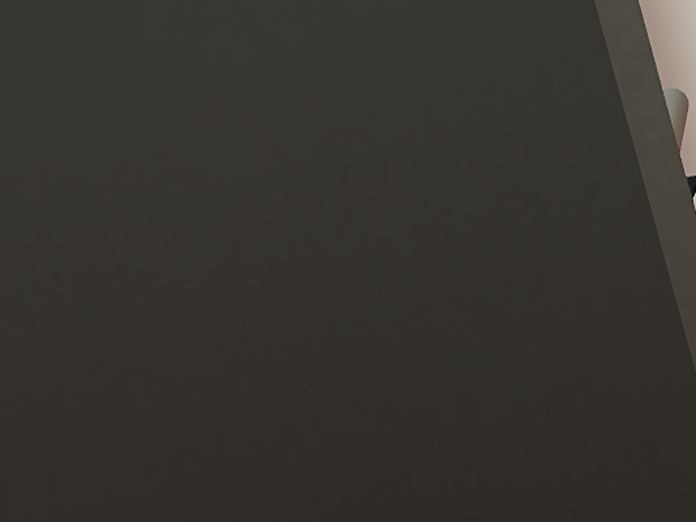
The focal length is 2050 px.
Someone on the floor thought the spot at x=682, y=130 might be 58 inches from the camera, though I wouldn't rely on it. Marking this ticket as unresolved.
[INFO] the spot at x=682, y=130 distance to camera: 49 inches
